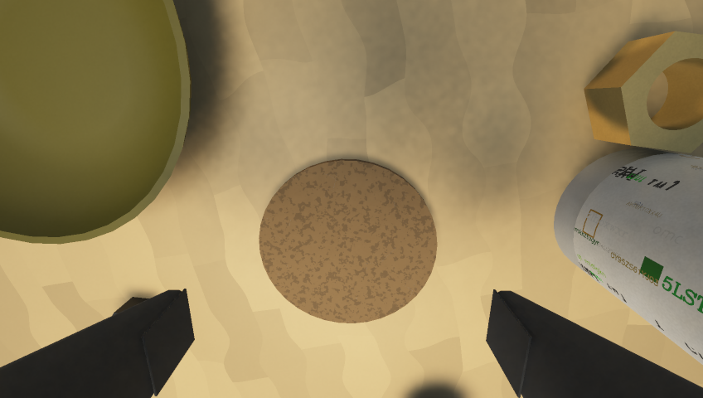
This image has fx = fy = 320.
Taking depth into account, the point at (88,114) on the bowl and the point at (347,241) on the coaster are 12.8 centimeters apart.
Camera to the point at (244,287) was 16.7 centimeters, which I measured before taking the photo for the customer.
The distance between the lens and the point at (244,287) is 16.7 centimeters.
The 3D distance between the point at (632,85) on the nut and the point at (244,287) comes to 18.5 centimeters.
